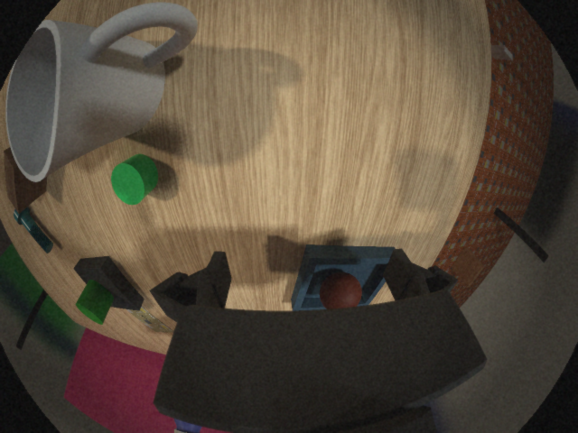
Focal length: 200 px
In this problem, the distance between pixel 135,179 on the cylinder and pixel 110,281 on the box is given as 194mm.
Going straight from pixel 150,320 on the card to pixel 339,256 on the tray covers 395mm.
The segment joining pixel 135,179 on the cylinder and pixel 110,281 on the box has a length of 194mm.
